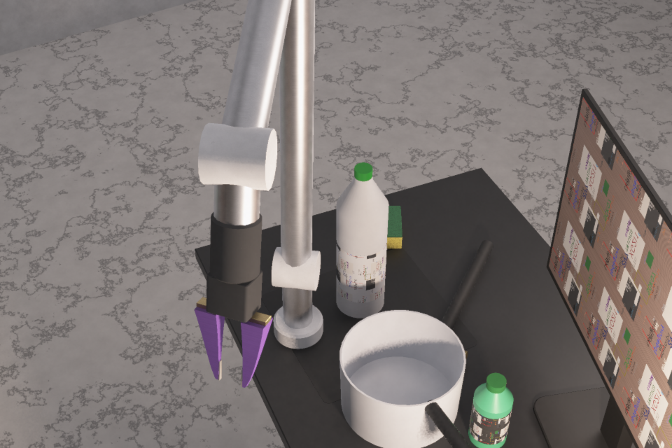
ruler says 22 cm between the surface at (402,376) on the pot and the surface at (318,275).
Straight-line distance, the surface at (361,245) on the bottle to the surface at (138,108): 207 cm.
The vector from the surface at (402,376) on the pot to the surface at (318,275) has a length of 22 cm.
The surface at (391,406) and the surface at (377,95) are 224 cm apart.
